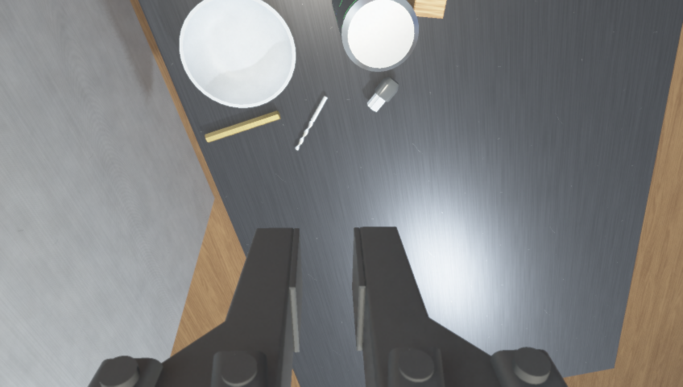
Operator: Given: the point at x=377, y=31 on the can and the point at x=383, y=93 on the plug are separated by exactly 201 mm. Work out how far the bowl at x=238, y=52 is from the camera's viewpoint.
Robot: Approximately 585 mm
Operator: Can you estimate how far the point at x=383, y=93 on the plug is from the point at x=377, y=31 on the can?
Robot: 201 mm
